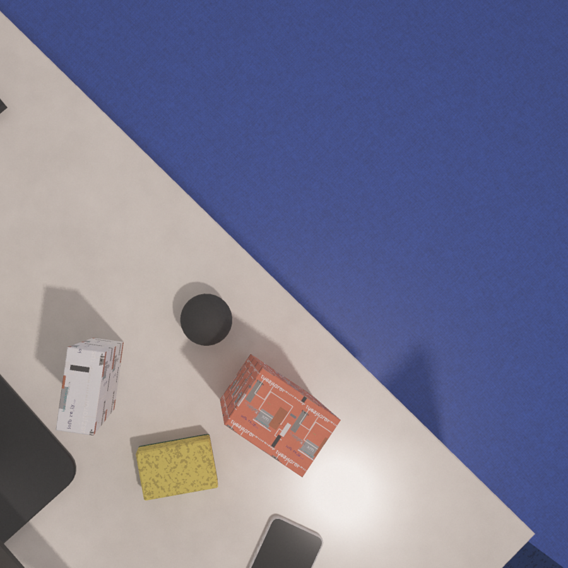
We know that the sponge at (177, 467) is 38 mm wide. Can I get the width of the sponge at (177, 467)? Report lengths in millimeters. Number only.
38
